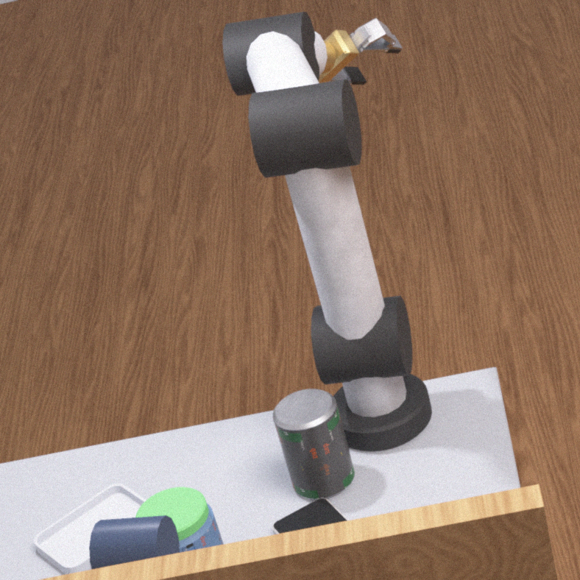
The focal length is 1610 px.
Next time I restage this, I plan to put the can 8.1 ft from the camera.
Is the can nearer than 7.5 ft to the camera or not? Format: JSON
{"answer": true}
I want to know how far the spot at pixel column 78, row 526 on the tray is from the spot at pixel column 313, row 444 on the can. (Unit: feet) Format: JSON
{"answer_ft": 1}
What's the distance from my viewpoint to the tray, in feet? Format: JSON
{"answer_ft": 6.2}
